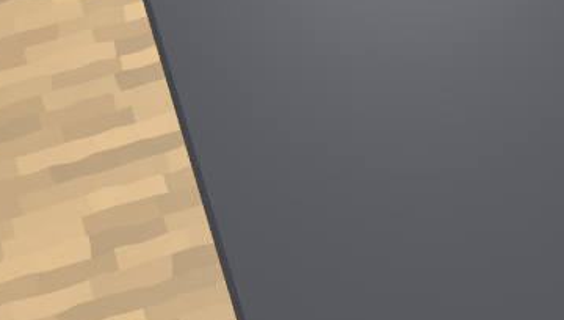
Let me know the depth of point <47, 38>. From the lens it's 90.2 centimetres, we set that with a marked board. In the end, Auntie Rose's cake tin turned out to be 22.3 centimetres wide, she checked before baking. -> The camera is 90.2 centimetres from point <47, 38>.
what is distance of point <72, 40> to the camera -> It's 89.9 centimetres away.
